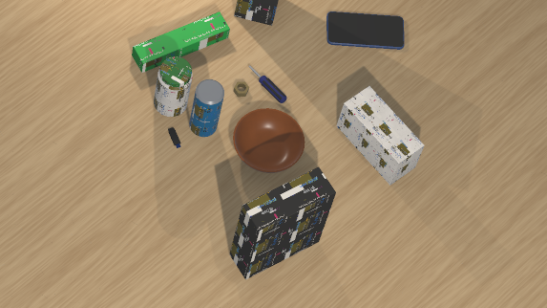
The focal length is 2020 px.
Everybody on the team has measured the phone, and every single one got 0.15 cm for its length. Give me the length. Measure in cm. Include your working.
0.15 cm can't be right, so I'll go by the picture.
Distance ~ 394.3 cm
Opposite edges: (327, 27), (403, 33)
Apparent size = sqrt((403 - 327)**2 + (33 - 27)**2) = 76 px
Actual size = distance * apparent size / focal length = 394.3 * 76 / 2020 = 14.8 cm
